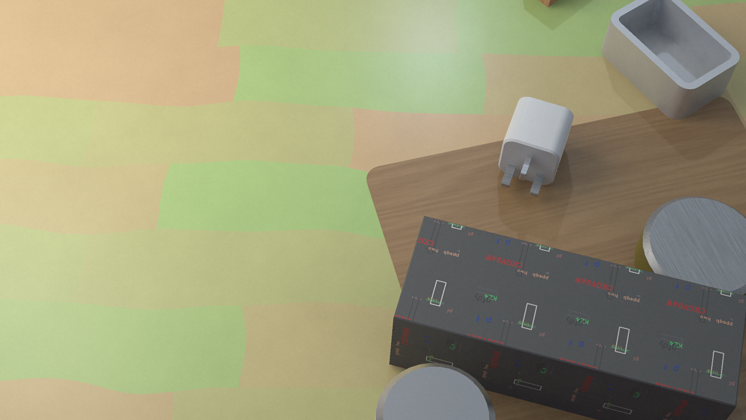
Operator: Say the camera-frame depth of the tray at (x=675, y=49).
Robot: About 914 mm.
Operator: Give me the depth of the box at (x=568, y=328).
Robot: About 699 mm.
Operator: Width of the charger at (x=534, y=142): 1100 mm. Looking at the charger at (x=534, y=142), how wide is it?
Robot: 1100 mm can't be right. It looks like about 43 mm.
